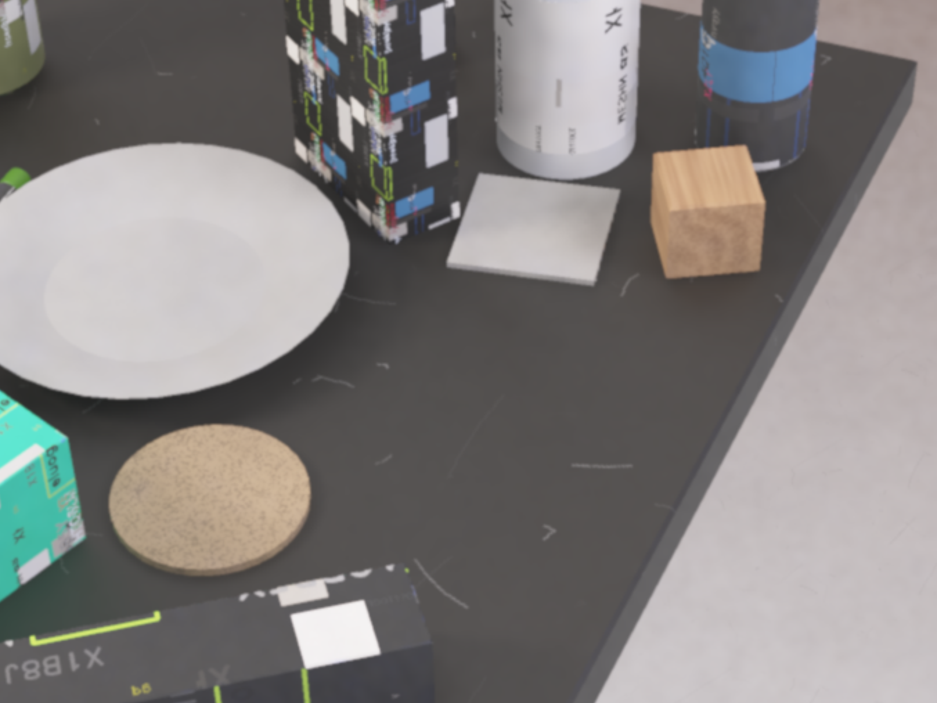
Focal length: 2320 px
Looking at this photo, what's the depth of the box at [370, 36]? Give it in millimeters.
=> The depth is 1032 mm.
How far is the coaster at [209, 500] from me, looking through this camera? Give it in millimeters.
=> About 980 mm.
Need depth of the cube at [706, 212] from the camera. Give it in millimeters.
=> Roughly 1038 mm.
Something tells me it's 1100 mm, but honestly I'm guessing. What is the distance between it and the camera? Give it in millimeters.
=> The camera is 1038 mm from the cube at [706, 212].
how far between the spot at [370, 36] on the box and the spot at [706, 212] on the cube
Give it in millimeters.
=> About 170 mm apart.
